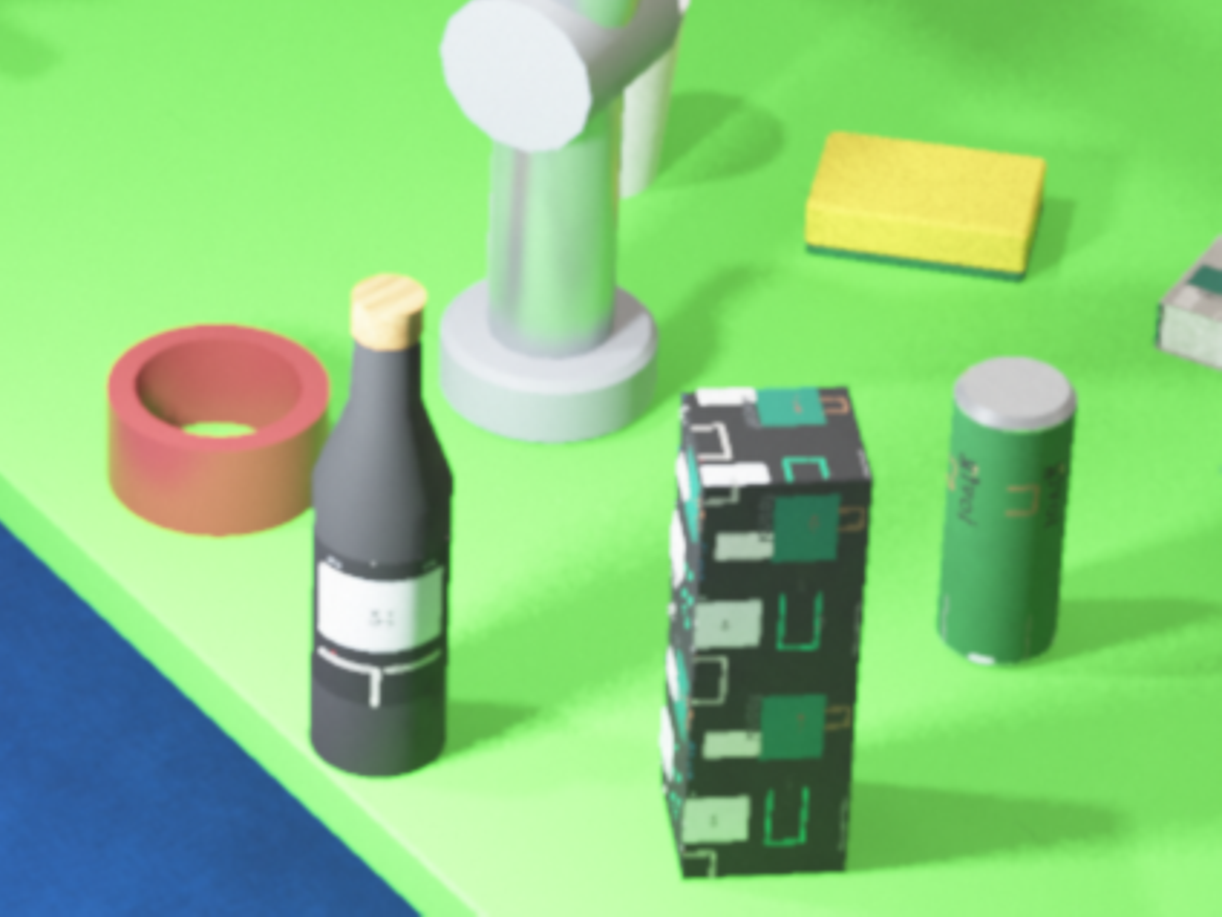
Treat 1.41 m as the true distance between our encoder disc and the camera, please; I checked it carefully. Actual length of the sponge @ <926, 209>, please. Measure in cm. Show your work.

Depth ≈ 354.0 cm
Endpoints: (812, 192), (1038, 222)
Span in pixels = √((1038 − 812)² + (222 − 192)²) = 228 px
Focal length ≈ 7520 px
Physical span = depth × span in pixels / focal length = 354.0 × 228 / 7520 = 10.7 cm
